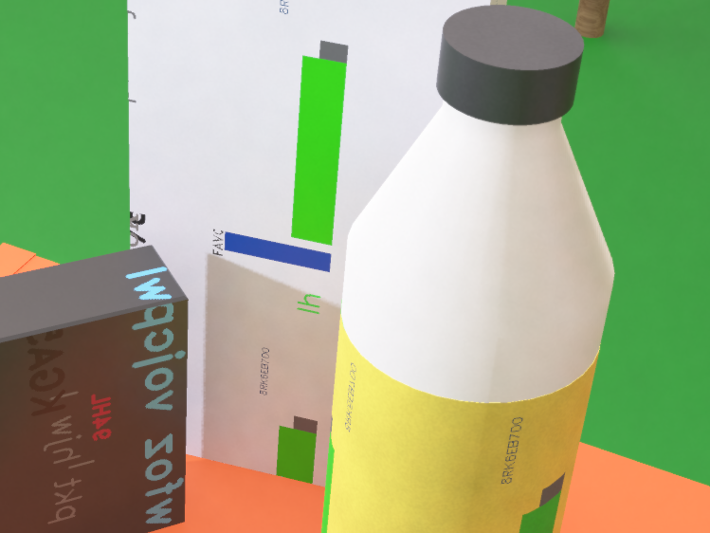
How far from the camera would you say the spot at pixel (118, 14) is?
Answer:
approximately 141 cm
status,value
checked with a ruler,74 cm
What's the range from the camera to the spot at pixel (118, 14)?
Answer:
74 cm
